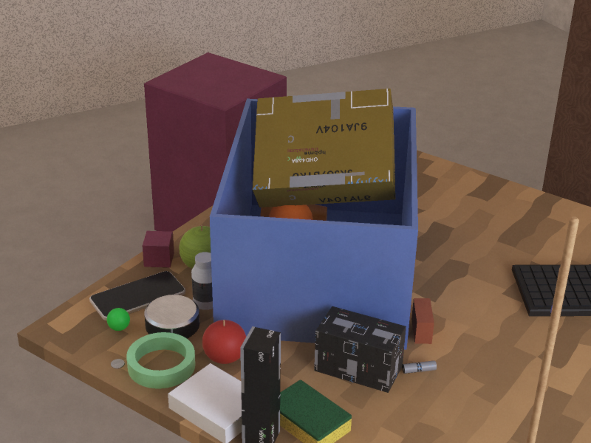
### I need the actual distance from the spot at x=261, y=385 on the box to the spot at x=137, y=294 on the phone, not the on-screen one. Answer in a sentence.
The spot at x=261, y=385 on the box and the spot at x=137, y=294 on the phone are 42cm apart.

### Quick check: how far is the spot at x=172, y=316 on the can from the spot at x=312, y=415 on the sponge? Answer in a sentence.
In the real scene, the spot at x=172, y=316 on the can and the spot at x=312, y=415 on the sponge are separated by 30cm, point to point.

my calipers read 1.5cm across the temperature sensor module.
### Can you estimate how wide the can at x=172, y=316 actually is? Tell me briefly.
In reality, the can at x=172, y=316 is 9cm wide.

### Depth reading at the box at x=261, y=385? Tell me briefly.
The depth of the box at x=261, y=385 is 128cm.

